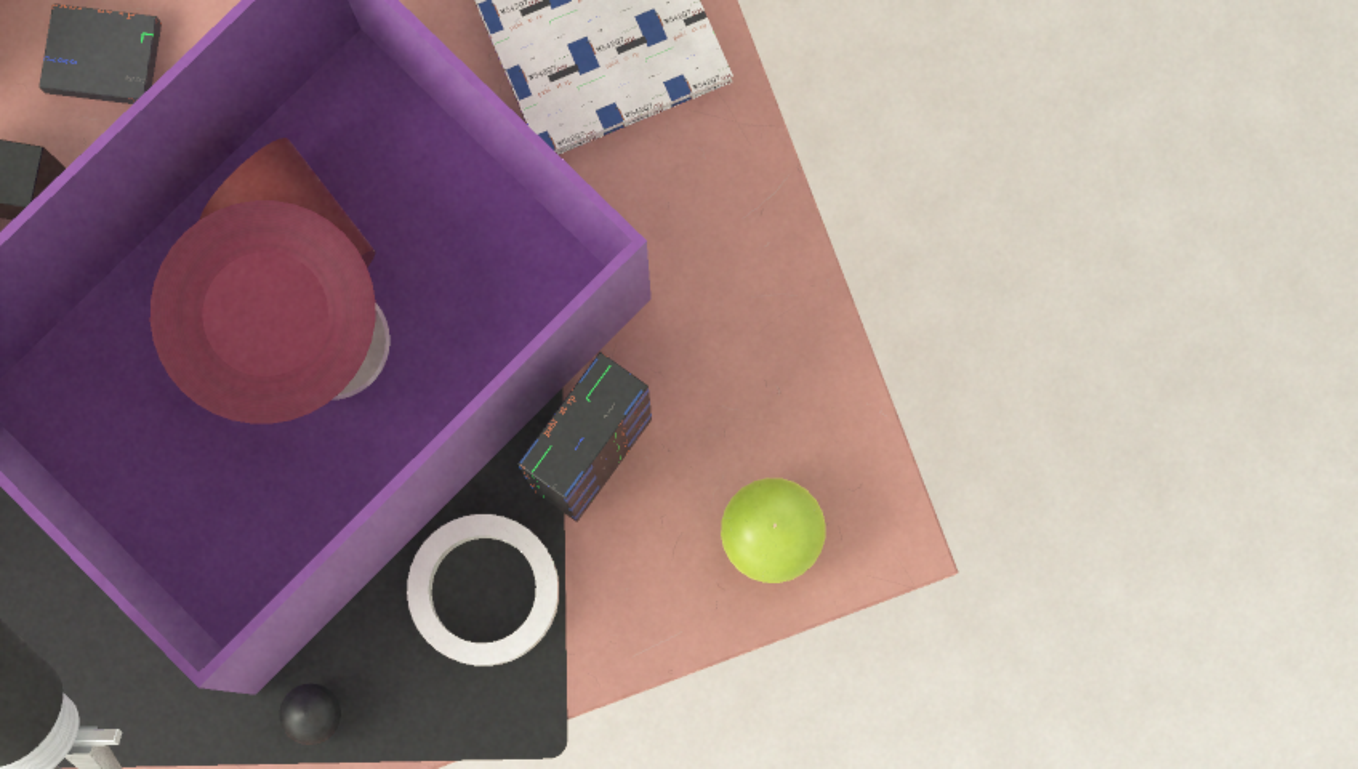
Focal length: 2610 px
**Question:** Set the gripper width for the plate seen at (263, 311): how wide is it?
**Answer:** Approximately 0.15m.

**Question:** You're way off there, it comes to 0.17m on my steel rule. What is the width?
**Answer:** 0.17m.

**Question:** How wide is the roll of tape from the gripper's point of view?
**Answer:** Approximately 0.12m.

